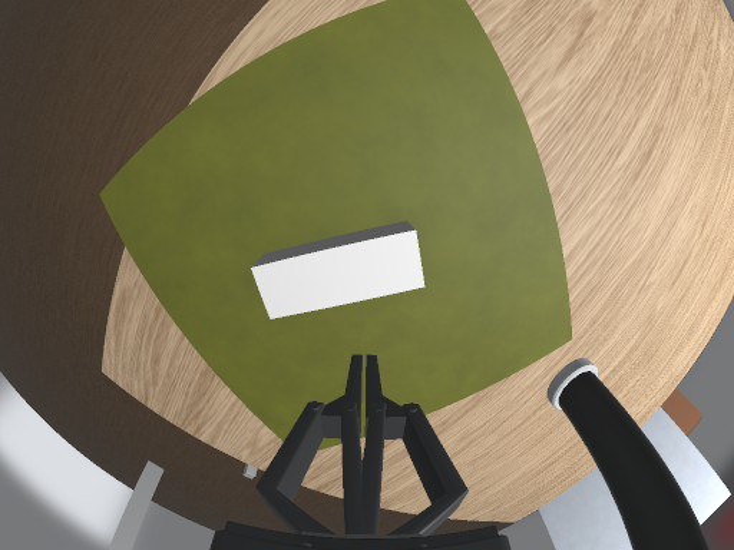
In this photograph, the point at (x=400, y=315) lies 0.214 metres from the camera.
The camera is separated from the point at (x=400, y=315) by 0.214 metres.
